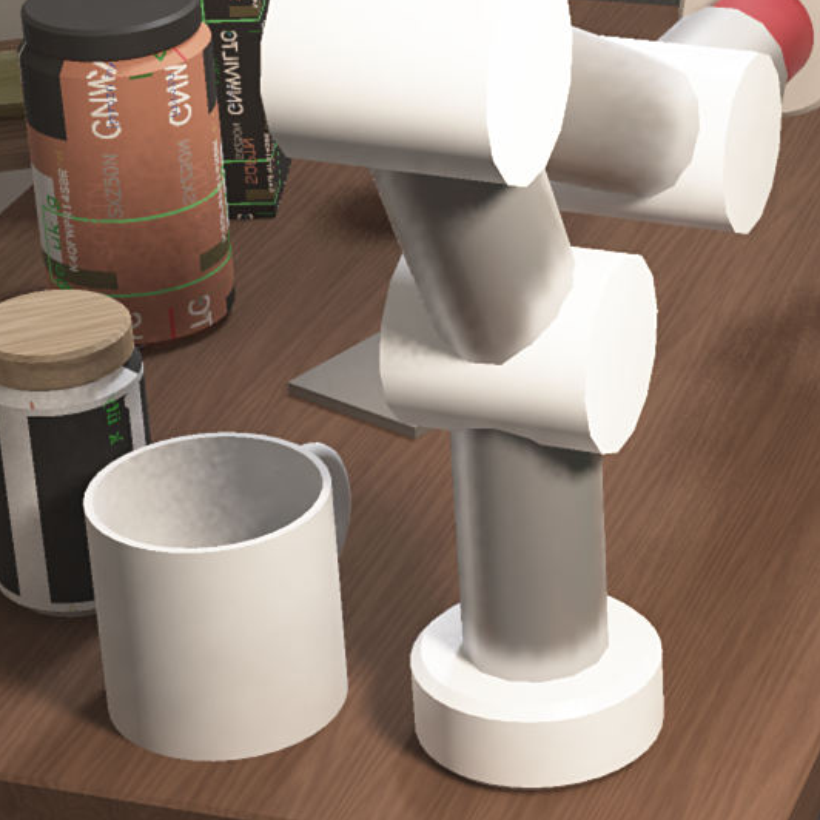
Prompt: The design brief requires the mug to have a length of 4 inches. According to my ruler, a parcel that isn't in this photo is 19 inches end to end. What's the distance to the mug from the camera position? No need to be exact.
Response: 45 inches.

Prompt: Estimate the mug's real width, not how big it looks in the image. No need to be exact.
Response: 3 inches.

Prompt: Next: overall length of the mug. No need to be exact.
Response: 5 inches.

